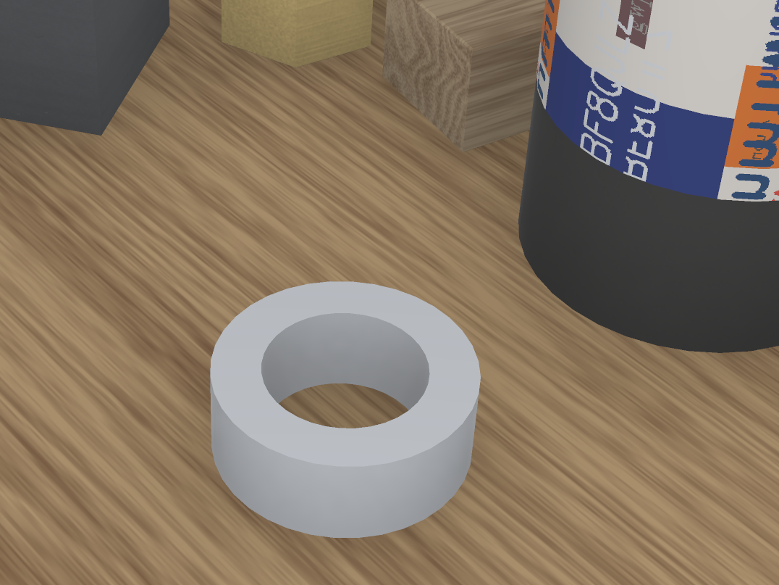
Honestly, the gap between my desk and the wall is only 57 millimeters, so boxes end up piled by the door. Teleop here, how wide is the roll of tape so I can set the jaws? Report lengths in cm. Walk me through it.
Depth ≈ 32.9 cm
Opposite edges: (211, 409), (476, 409)
Span in the image = 476 - 211 = 265 px
Focal length ≈ 1770 px
Physical span = depth × span in the image / focal length = 32.9 × 265 / 1770 = 4.9 cm
